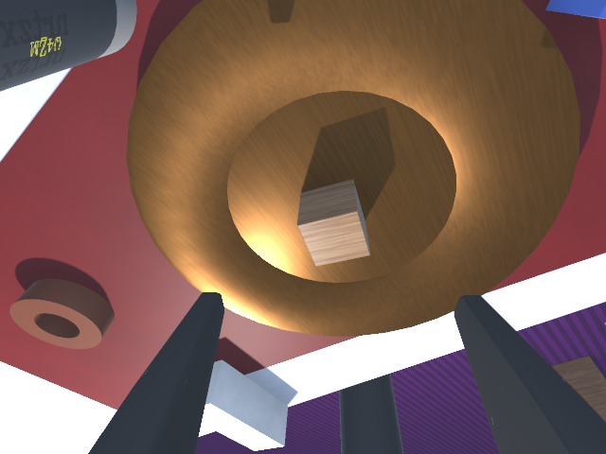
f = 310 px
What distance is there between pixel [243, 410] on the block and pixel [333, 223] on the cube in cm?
Approx. 23.6 centimeters
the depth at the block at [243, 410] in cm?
Approx. 28.7 centimeters
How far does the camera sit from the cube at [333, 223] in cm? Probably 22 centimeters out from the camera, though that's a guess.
Approx. 14.1 centimeters
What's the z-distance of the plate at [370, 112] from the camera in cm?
Approx. 13.7 centimeters
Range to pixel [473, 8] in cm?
Approx. 10.4 centimeters
